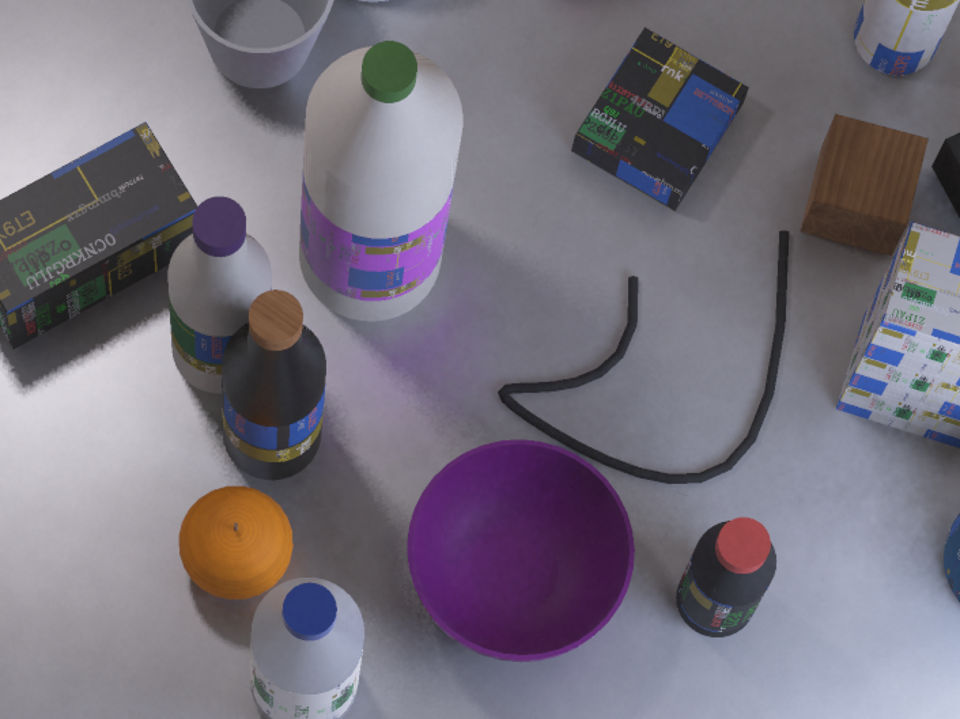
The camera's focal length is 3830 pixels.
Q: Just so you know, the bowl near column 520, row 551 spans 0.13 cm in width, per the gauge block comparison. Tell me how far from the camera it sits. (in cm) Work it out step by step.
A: 0.13 cm can't be right, so I'll go by the picture.
Physical size ≈ 13.2 cm
Opposite edges: (441, 471), (599, 630)
Size in pixels = √((599 − 441)² + (630 − 471)²) = 224 px
Depth = focal length × physical size ÷ size in pixels = 3830 × 13.2 ÷ 224 = 225.7 cm
